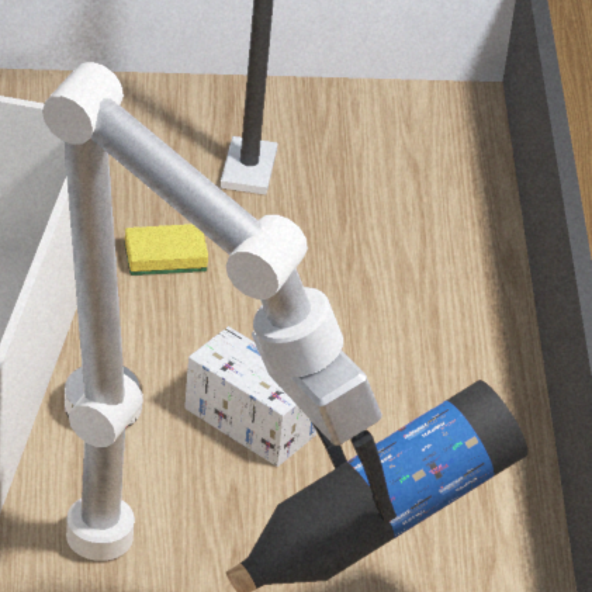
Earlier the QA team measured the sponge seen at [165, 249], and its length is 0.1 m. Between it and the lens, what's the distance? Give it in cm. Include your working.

Real size: about 10.0 cm (as stated)
Endpoints: (127, 251), (206, 247)
Size in the image = sqrt((206 - 127)^2 + (251 - 247)^2) = 79 px
Focal length: about 3040 px
Depth = focal length * real size / size in the image = 3040 * 10.0 / 79 = 384.8 cm
